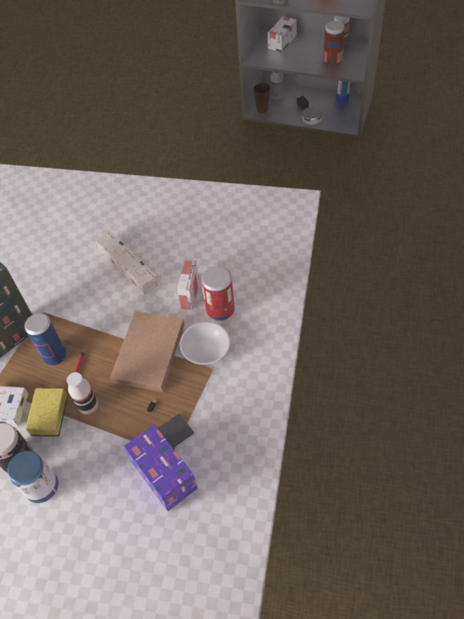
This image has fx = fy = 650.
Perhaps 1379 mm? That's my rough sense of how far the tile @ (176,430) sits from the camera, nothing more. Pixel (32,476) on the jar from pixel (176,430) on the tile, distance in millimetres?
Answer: approximately 292 mm
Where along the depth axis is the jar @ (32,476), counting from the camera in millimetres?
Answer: approximately 1183 mm
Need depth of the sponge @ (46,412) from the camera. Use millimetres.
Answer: approximately 1339 mm
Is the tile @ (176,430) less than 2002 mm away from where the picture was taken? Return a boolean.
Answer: true
